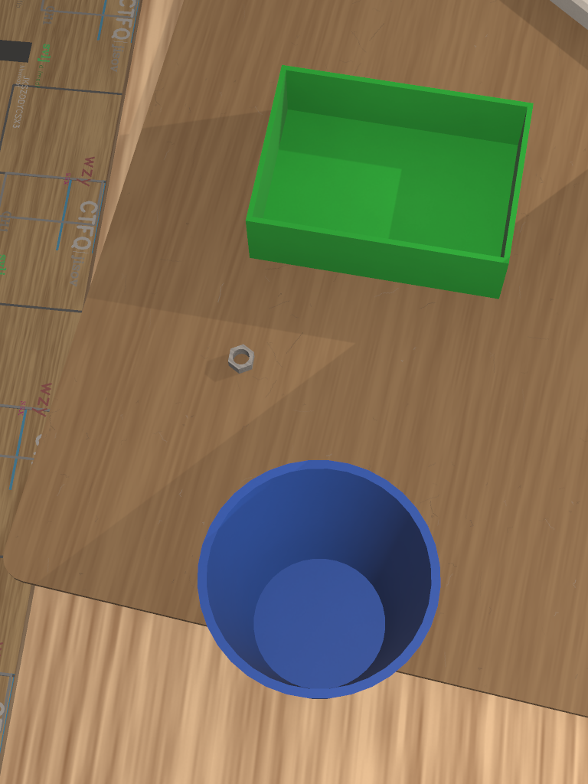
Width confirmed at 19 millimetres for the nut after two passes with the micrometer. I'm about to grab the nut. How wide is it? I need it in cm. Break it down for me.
Actual span ≈ 1.9 cm, as given
There's nothing to calculate: the width is 1.9 cm.
